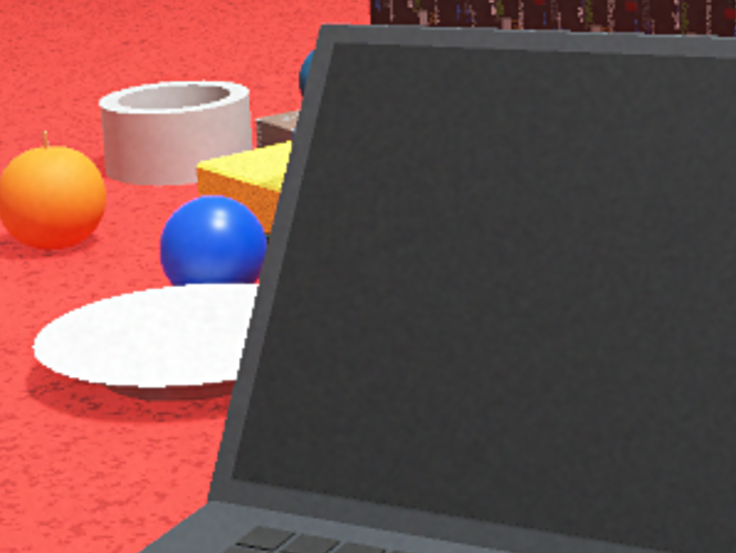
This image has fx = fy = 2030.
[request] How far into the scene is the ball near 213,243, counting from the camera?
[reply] roughly 103 centimeters
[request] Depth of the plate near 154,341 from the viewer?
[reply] roughly 99.7 centimeters
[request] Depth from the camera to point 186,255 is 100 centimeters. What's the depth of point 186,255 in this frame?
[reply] 100 centimeters
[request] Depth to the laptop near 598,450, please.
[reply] roughly 70.3 centimeters
